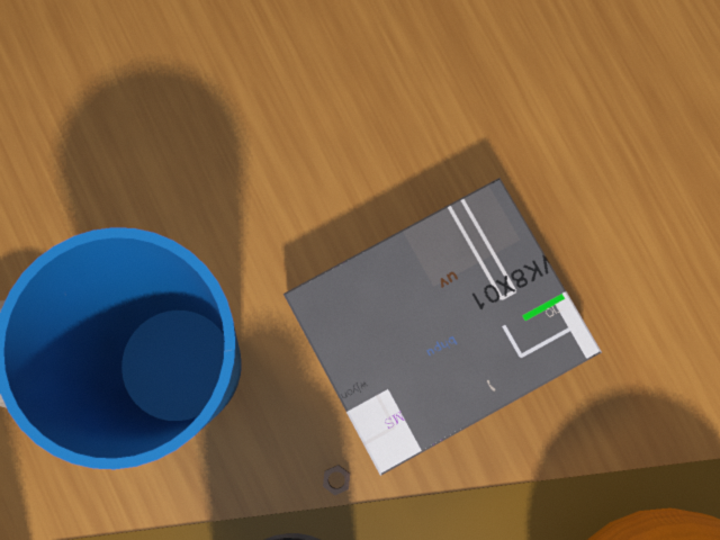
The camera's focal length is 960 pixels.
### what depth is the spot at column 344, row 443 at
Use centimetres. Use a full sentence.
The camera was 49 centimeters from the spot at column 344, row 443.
In camera coordinates, the spot at column 344, row 443 has a depth of 49 centimeters.

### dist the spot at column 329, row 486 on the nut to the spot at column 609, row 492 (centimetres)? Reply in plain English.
Straight-line distance, the spot at column 329, row 486 on the nut to the spot at column 609, row 492: 14.2 centimeters.

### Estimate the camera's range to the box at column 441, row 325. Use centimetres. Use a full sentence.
Relative to the camera, the box at column 441, row 325 sits at a depth of 46.1 centimeters.

